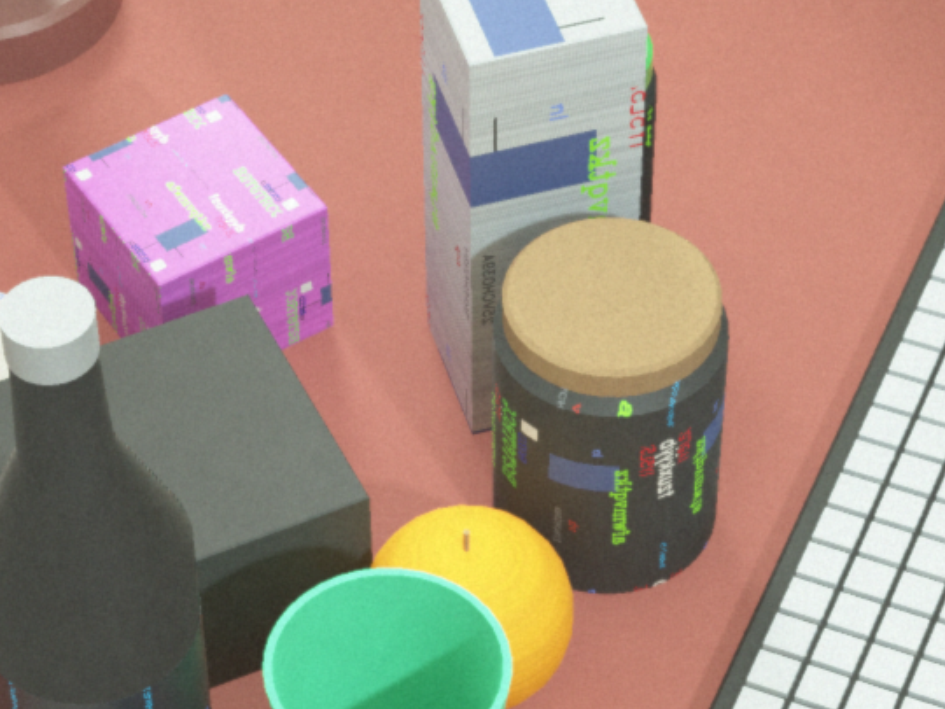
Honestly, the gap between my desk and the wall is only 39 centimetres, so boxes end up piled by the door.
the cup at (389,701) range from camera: 125 centimetres
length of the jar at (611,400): 15 centimetres
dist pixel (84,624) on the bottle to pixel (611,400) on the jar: 25 centimetres
